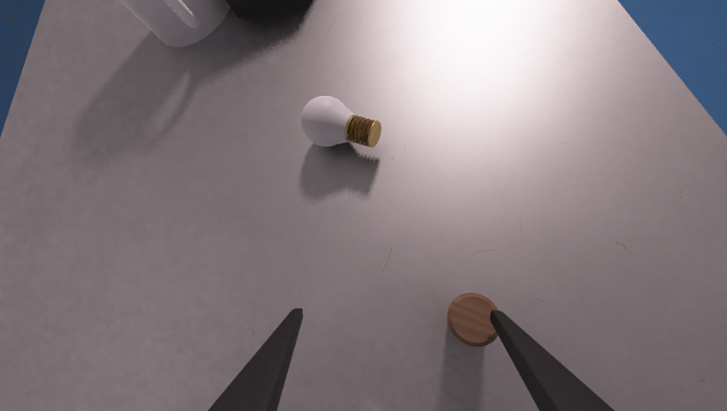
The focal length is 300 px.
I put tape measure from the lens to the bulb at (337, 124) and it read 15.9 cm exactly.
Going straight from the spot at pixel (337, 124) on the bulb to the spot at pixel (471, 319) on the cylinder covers 11.2 cm.
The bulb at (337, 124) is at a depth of 15.9 cm.
